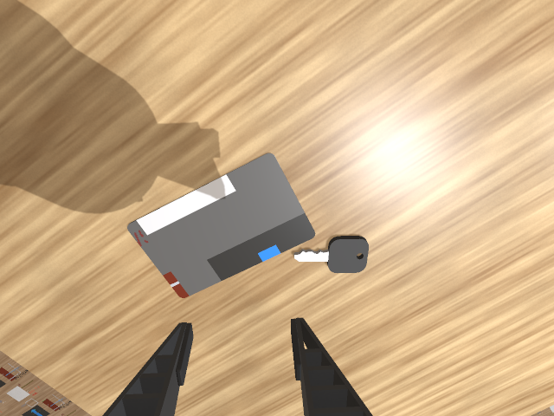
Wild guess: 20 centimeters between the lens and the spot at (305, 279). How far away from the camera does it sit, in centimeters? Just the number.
23

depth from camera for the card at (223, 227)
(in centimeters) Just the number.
21

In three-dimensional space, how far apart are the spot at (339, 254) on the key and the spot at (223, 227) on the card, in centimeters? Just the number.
6

